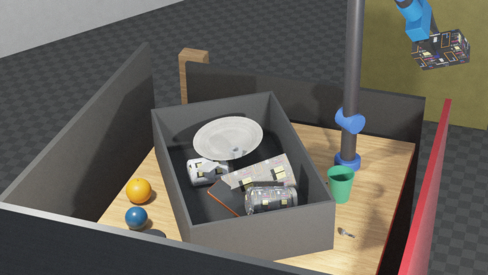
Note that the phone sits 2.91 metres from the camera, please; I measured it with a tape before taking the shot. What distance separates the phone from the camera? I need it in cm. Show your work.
Distance from the camera = 291.0 cm (as stated)
There's nothing to calculate: the depth is 291.0 cm.
